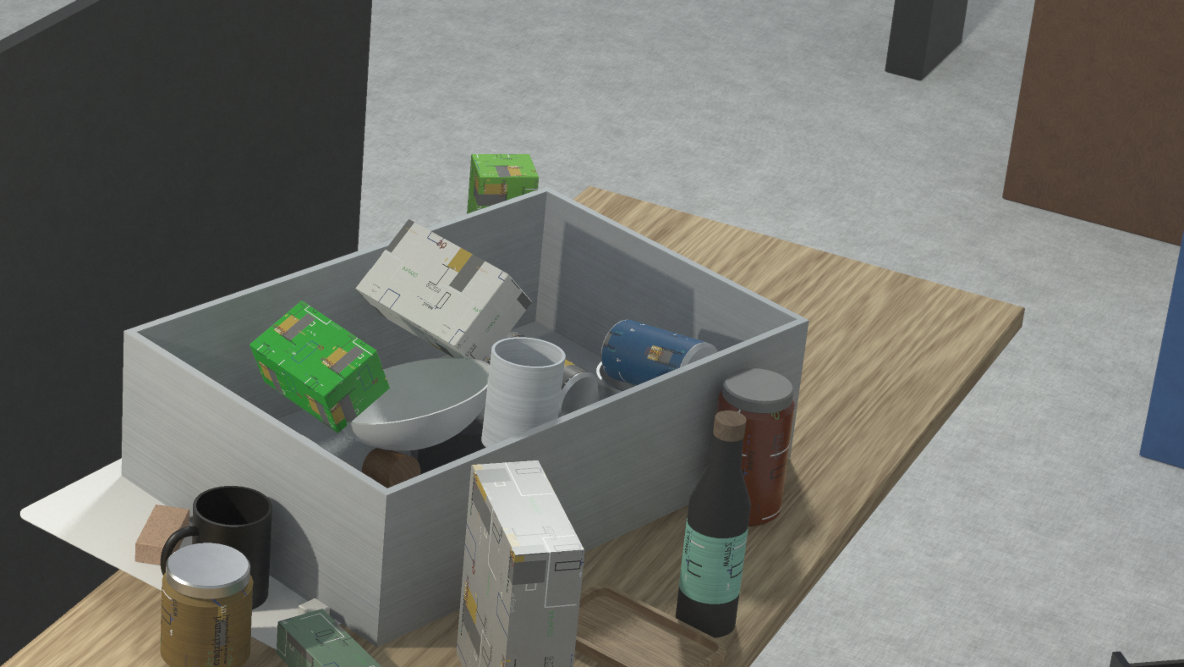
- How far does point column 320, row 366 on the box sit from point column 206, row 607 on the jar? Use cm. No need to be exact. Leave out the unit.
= 34
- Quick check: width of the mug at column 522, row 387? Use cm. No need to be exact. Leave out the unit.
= 7
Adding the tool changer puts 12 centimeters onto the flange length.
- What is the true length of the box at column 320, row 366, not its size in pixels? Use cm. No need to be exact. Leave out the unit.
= 13
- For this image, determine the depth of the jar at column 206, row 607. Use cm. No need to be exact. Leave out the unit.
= 278
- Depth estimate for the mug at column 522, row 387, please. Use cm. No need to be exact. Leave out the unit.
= 296
